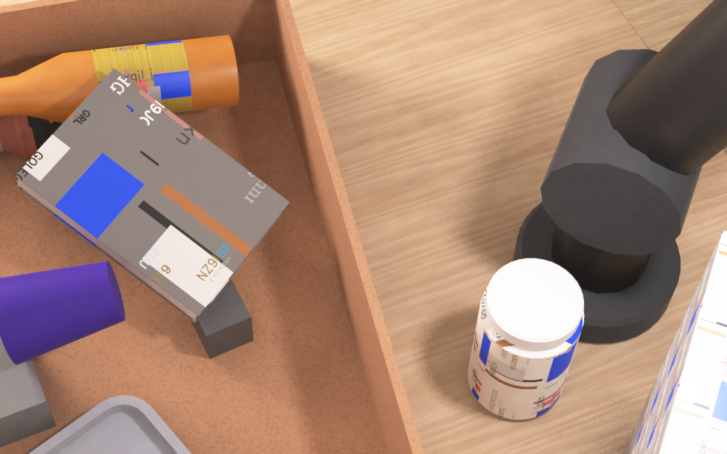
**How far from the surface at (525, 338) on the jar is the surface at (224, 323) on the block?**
Roughly 0.242 meters.

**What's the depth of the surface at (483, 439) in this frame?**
Looks like 1.031 meters.

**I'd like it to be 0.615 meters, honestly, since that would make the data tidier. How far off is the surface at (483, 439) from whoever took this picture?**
Roughly 1.031 meters from the viewpoint.

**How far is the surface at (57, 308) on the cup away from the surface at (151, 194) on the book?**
About 0.127 meters, straight-line.

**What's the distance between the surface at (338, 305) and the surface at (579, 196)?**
I get 0.241 meters.

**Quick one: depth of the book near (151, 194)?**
Roughly 1.04 meters.

